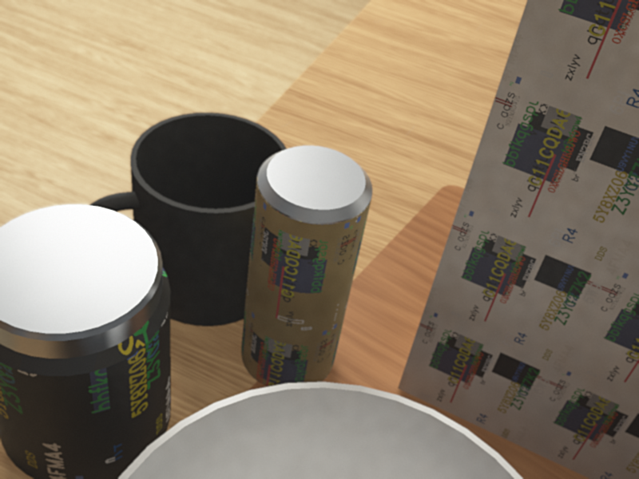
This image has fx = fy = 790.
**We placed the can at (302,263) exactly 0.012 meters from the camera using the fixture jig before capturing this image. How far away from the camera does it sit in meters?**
That 0.012 meters doesn't fit this picture. I'd estimate 0.36 meters.

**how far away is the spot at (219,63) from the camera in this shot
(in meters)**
1.822 meters

